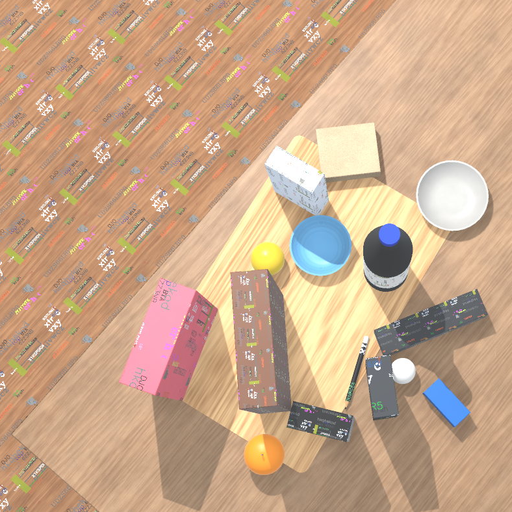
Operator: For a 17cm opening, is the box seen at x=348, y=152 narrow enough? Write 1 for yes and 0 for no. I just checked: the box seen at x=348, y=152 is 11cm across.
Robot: 1
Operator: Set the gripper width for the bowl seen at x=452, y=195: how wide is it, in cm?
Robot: 14cm
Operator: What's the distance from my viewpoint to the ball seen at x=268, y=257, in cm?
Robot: That's 181cm.
